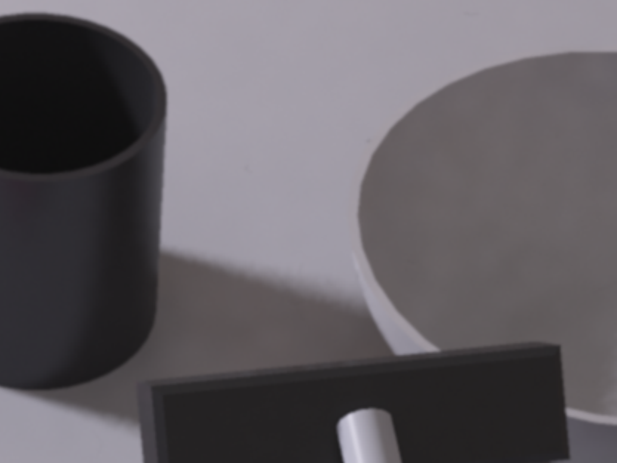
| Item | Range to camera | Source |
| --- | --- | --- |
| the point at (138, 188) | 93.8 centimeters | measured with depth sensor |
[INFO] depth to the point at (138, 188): 93.8 centimeters.
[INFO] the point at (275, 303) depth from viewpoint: 99.2 centimeters.
